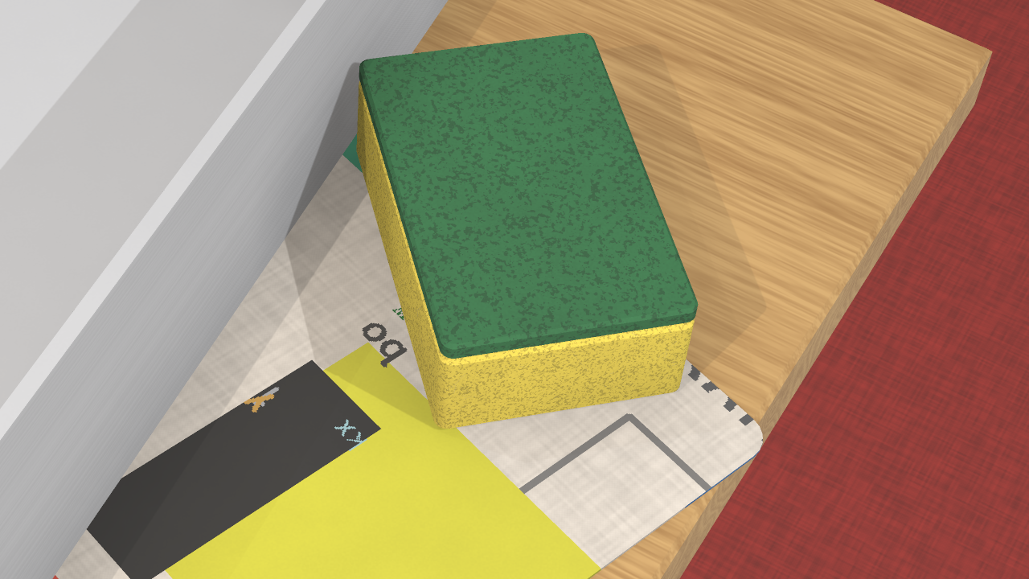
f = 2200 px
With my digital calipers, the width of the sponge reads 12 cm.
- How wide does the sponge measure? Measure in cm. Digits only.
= 12
